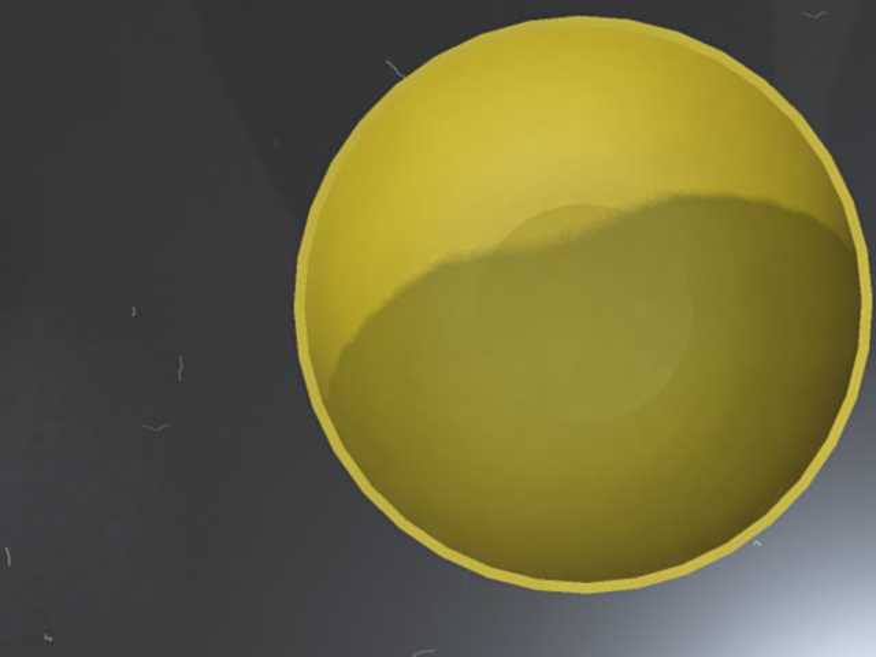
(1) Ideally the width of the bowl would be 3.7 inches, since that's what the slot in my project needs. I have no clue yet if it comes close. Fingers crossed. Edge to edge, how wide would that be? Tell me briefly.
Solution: Around 6.6 inches, I'd say.
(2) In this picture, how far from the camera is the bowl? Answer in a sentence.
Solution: It's roughly 37.8 inches from the lens.
